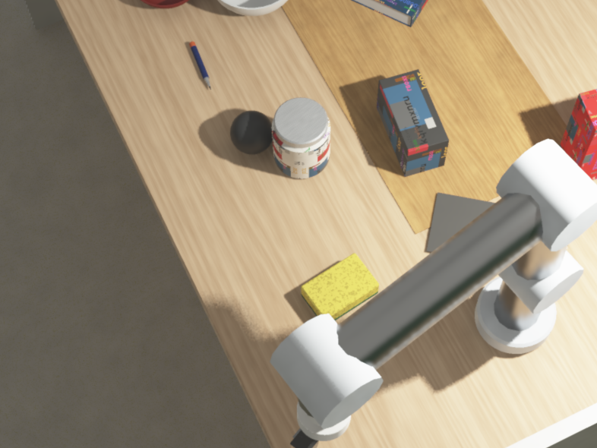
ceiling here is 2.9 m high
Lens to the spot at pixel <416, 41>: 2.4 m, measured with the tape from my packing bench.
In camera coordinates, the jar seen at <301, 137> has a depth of 2.2 m.
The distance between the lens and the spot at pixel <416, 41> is 2.4 m.
